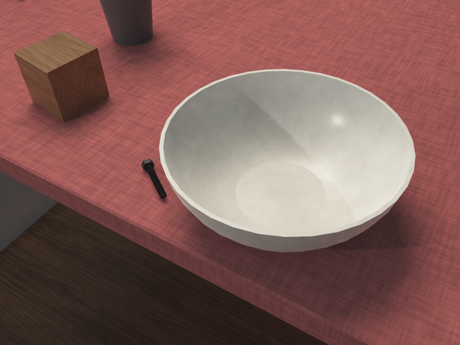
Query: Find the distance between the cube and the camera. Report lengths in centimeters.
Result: Its depth is about 44 cm.
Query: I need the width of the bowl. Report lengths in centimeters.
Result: I'd estimate 17.7 cm.
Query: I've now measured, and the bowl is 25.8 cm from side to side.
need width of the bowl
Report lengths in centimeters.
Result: You said it's 25.8 cm.
